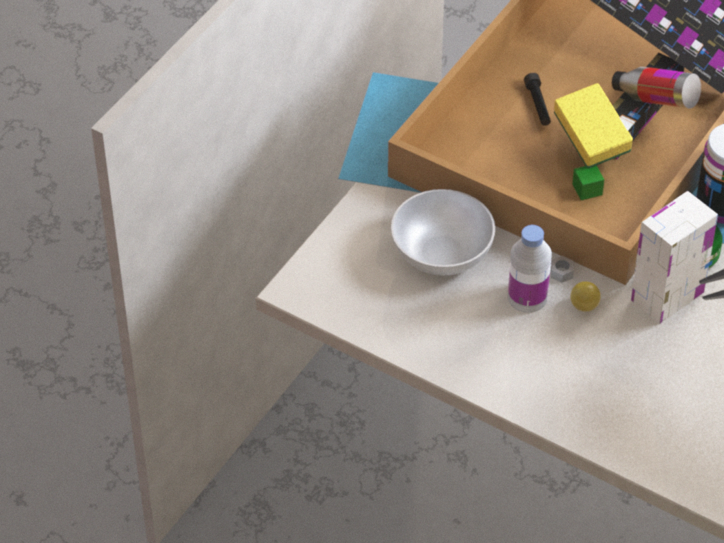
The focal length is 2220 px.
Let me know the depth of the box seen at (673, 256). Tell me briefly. I'd say 3.02 meters.
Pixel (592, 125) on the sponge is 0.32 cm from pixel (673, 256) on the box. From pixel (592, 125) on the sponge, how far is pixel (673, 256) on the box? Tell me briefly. About 0.32 meters, going by the photo. Is 0.32 cm a typo?
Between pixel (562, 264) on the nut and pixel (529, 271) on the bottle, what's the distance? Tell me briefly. About 0.13 meters.
